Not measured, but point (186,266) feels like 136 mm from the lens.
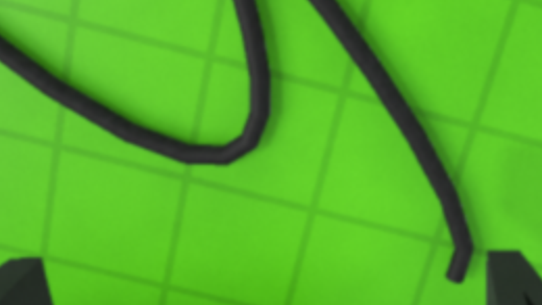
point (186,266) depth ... 219 mm
